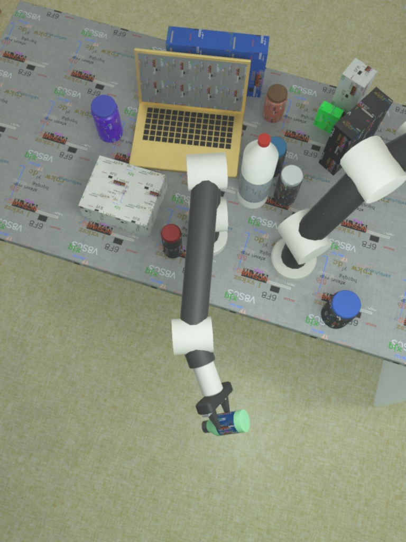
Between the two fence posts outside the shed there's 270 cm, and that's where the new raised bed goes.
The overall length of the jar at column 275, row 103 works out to 12 cm.
